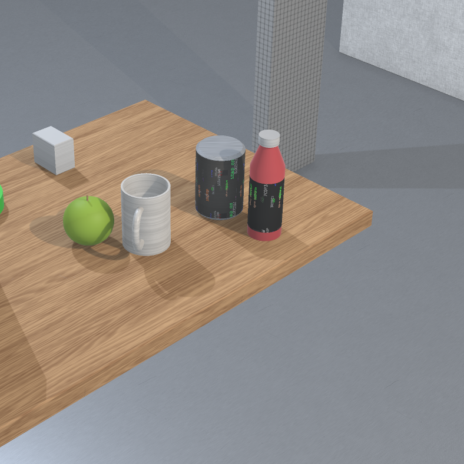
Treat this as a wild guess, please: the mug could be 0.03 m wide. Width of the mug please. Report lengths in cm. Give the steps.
Distance from the camera ≈ 155.3 cm
Endpoints: (121, 214), (170, 214)
Size in the image = 170 - 121 = 49 px
Focal length ≈ 1100 px
Physical size = distance from the camera · size in the image / focal length = 155.3 · 49 / 1100 = 6.9 cm
